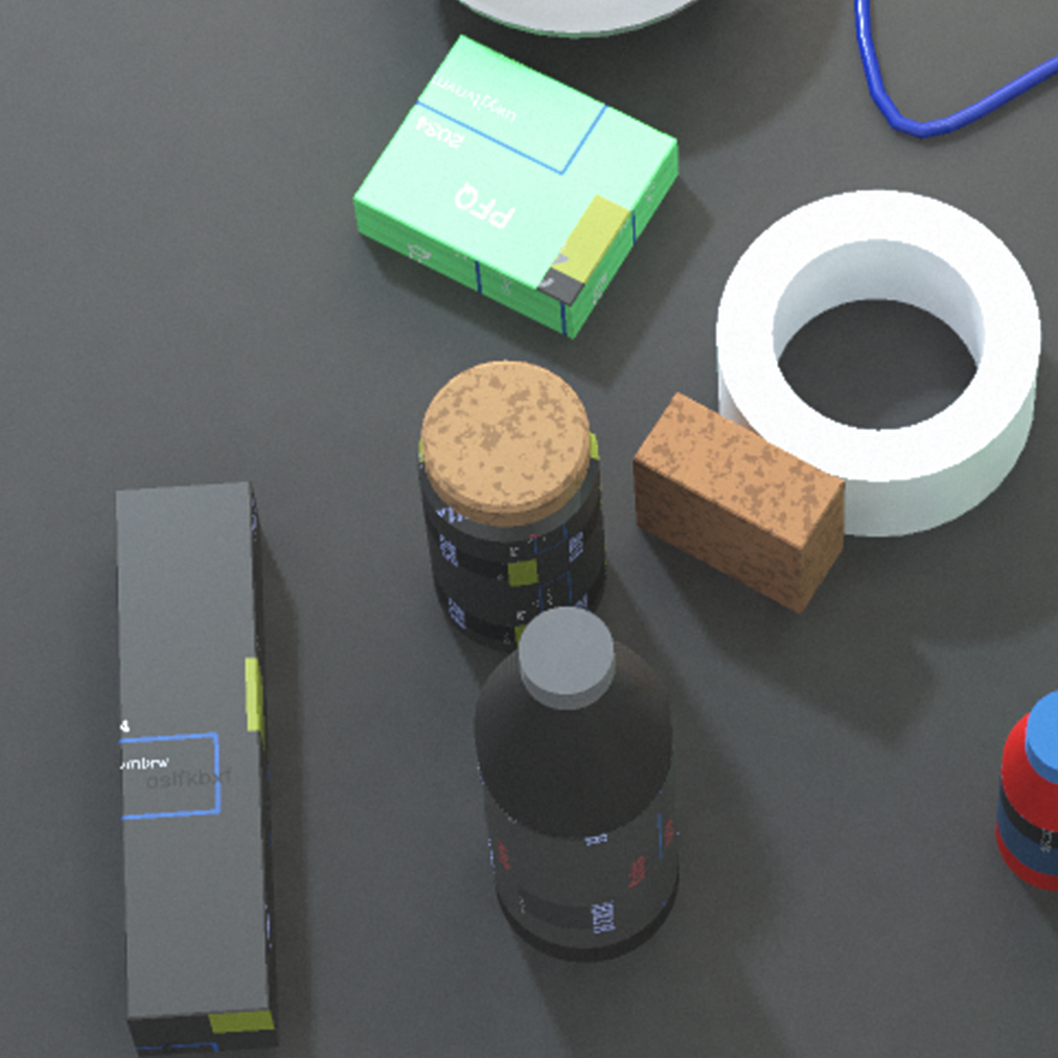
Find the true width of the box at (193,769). 0.05 metres.
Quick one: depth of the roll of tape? 1.99 metres.
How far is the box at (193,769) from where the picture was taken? 1.9 metres.
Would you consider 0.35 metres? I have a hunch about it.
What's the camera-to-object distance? 1.9 metres.
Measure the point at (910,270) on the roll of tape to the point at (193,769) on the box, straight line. 0.32 metres.
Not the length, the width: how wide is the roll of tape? 0.12 metres.
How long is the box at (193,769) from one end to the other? 0.2 metres.
